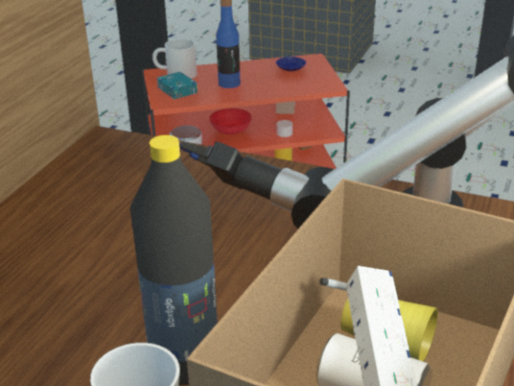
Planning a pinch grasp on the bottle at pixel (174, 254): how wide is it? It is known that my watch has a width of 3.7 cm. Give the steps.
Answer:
Distance from the camera: about 87.9 cm
Opposite edges: (137, 262), (213, 258)
Size in pixels = sqrt((213 - 137)^2 + (262 - 258)^2) = 76 px
Focal length: about 790 px
Actual size = distance from the camera * size in pixels / focal length = 87.9 * 76 / 790 = 8.5 cm
